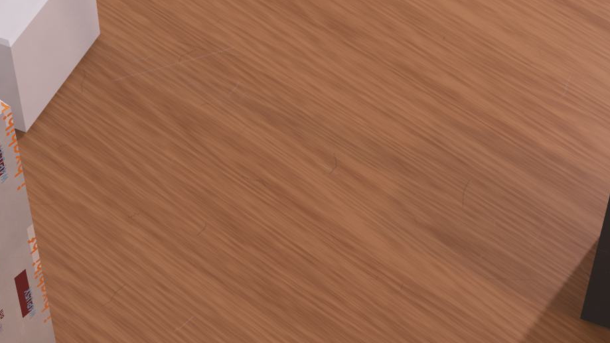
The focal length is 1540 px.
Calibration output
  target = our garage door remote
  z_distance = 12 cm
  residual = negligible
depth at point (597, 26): 83 cm
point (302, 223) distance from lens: 74 cm
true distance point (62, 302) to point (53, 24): 15 cm
